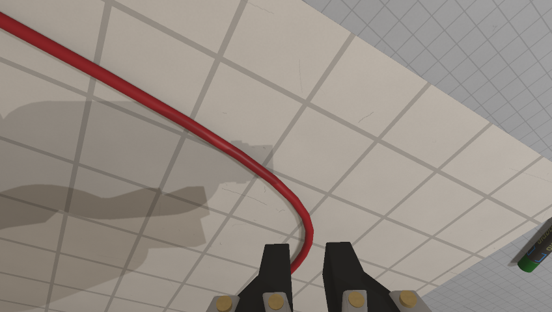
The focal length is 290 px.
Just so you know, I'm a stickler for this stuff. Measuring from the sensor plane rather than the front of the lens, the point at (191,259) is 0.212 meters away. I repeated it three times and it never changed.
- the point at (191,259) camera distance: 0.212 meters
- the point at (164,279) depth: 0.227 meters
